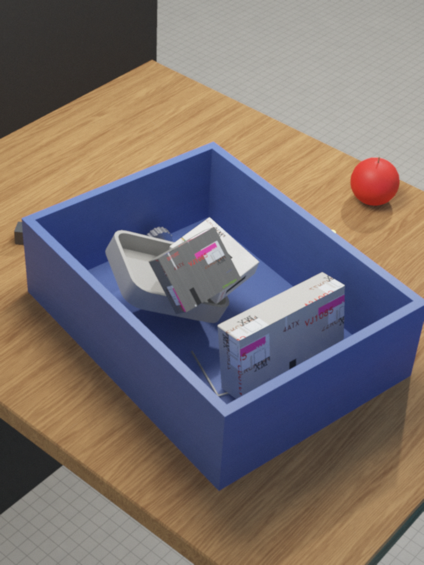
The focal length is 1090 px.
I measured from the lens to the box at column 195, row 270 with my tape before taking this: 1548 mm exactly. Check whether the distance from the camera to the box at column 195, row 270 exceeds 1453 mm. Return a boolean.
True
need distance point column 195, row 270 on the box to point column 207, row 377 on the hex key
Around 164 mm
